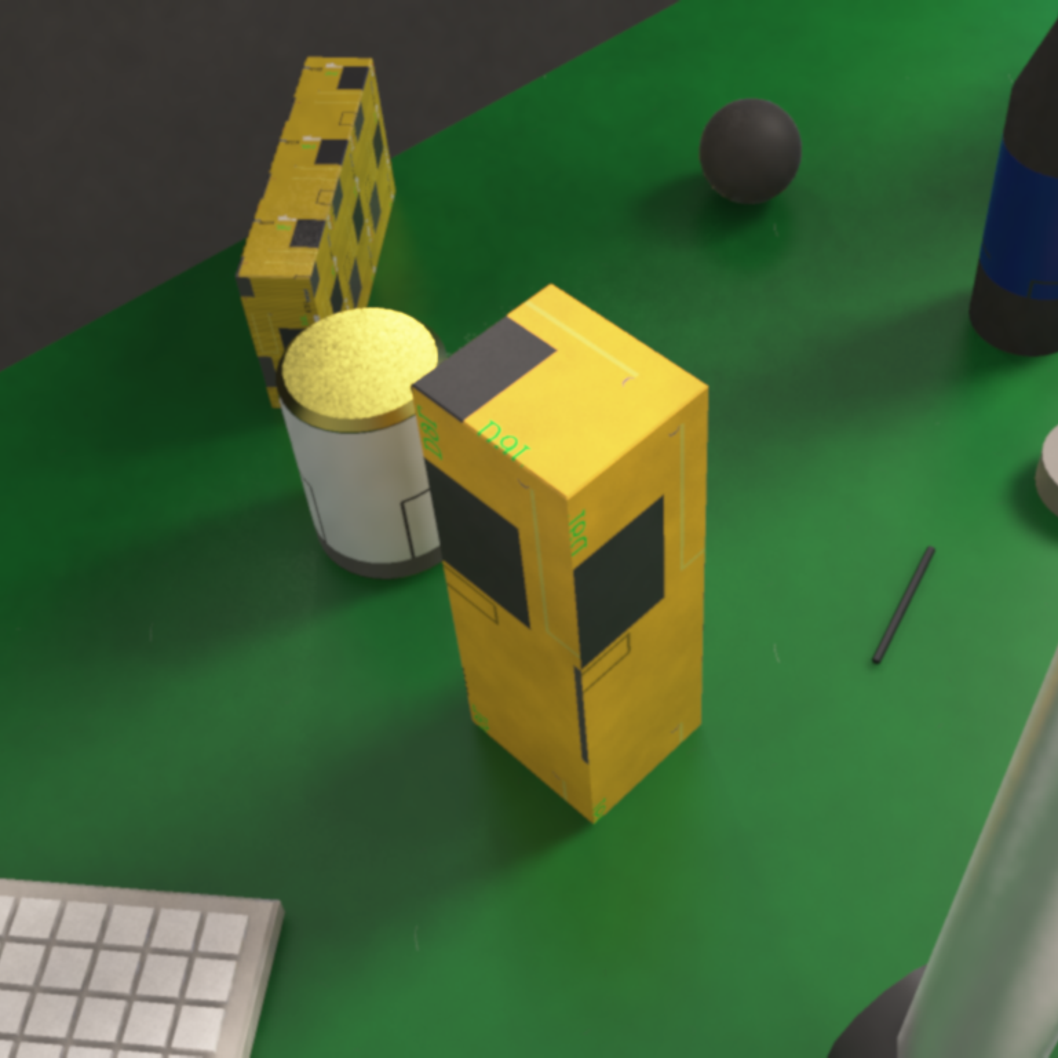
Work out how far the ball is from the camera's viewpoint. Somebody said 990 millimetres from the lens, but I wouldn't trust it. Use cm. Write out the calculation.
Actual size ~ 5.5 cm
Edges: (700, 150), (801, 150)
Size in pixels = 801 - 700 = 101 px
Focal length ~ 1600 px
Depth = focal length * actual size / size in pixels = 1600 * 5.5 / 101 = 87.1 cm
